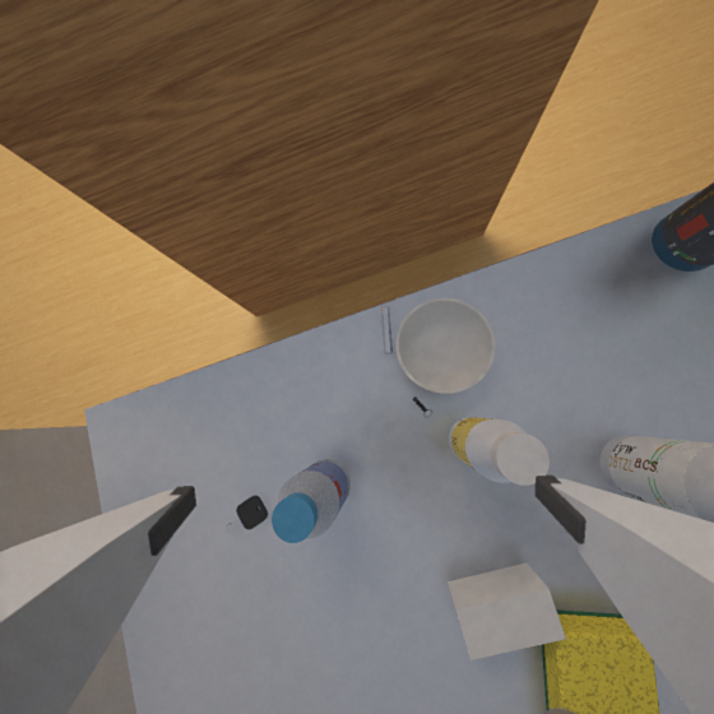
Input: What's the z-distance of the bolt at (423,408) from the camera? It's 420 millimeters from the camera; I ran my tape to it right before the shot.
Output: The scene depth at the bolt at (423,408) is 420 millimeters.
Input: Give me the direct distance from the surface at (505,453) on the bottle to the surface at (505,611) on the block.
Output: As the crow flies, the surface at (505,453) on the bottle to the surface at (505,611) on the block is 201 millimeters.
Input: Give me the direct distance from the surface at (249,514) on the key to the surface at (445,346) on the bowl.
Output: The straight-line distance between the surface at (249,514) on the key and the surface at (445,346) on the bowl is 325 millimeters.
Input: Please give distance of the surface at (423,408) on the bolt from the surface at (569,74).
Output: Between the surface at (423,408) on the bolt and the surface at (569,74), the distance is 1838 millimeters.
